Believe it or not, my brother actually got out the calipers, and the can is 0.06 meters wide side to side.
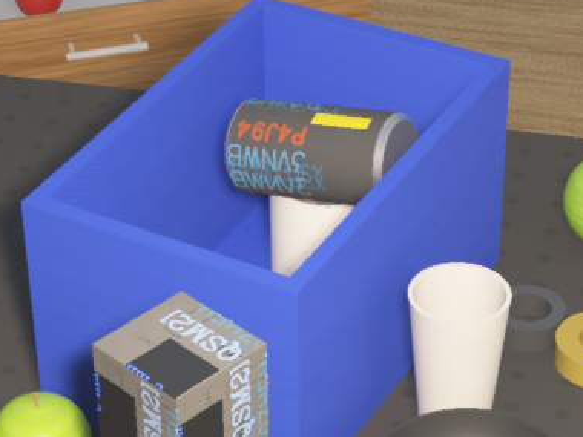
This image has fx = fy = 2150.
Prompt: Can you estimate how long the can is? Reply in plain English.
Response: Along its longest axis, the can measures 0.12 meters.

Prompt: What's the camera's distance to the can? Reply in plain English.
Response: The camera sees the can at a depth of 1.35 meters.

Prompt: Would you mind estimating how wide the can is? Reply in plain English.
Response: In reality, the can is 0.06 meters wide.

